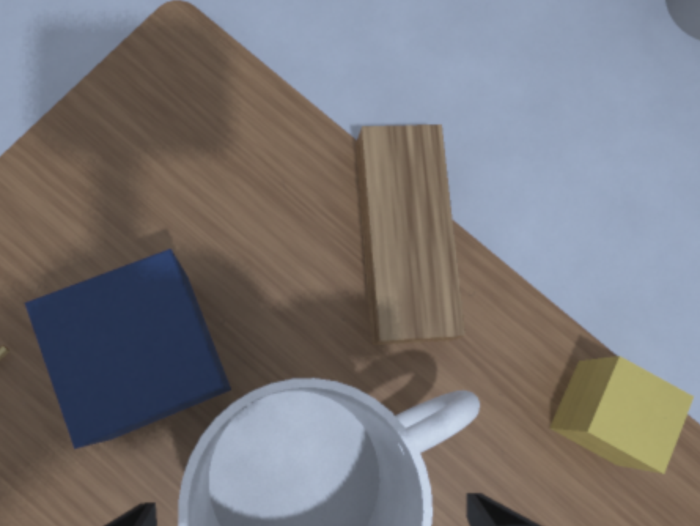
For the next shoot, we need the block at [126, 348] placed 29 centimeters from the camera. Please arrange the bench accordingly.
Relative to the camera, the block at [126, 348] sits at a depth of 23.1 centimeters.
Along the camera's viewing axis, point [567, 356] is 31.4 centimeters out.
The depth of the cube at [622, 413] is 27.4 centimeters.
